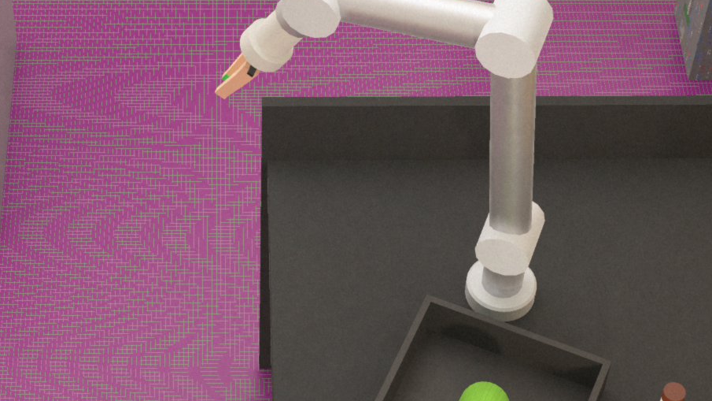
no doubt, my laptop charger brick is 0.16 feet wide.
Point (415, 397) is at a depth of 10 feet.
